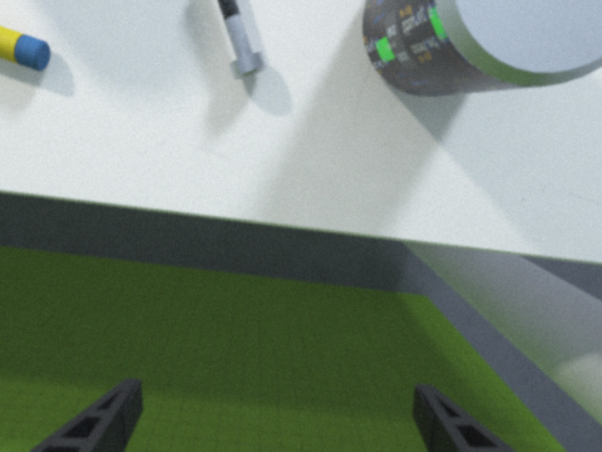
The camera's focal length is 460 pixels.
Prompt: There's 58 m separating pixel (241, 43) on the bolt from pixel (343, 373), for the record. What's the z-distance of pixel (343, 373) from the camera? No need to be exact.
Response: Approx. 71 cm

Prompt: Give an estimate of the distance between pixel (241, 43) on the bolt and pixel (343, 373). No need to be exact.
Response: Roughly 58 cm. The 58 m figure must have the wrong number or unit.

